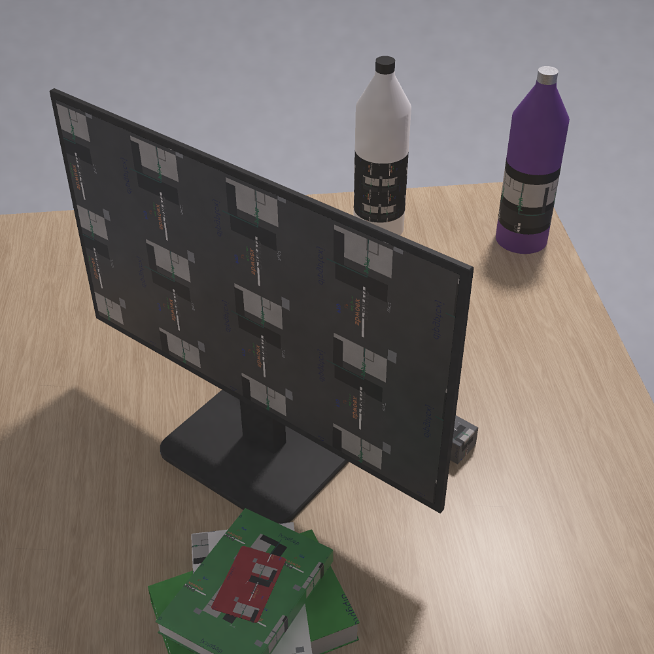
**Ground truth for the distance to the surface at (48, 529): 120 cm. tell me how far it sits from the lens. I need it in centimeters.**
120 cm

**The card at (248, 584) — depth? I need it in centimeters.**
104.9 cm

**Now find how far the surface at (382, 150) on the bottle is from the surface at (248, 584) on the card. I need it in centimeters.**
74.9 cm

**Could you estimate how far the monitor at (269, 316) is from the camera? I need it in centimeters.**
110.1 cm

